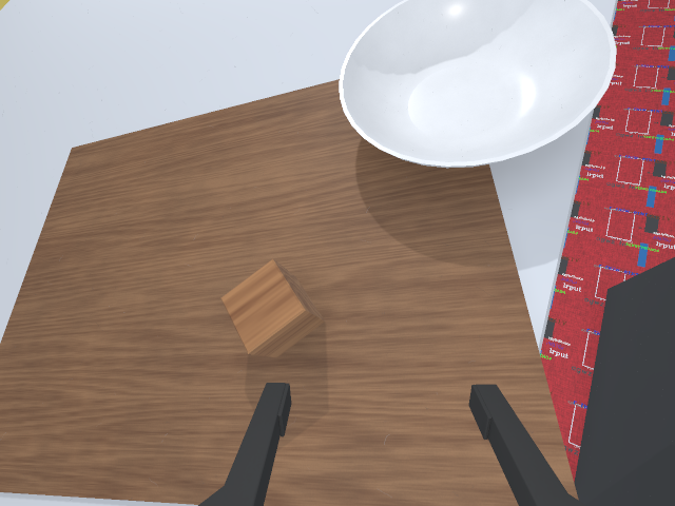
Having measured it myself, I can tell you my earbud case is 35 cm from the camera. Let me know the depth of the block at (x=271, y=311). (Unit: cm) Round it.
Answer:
18 cm
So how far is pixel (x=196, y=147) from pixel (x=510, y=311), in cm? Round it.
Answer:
31 cm
